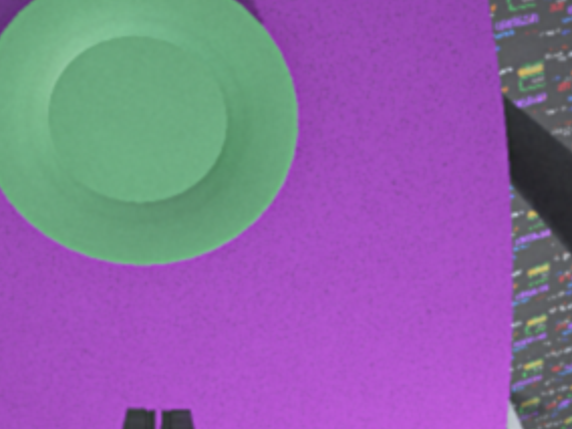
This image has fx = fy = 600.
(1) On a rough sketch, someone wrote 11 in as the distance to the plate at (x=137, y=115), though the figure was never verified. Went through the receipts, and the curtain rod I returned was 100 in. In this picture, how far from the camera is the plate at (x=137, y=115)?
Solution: 13.7 in from the camera.
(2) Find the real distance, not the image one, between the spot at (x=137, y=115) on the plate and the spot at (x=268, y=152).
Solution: About 3.2 in.
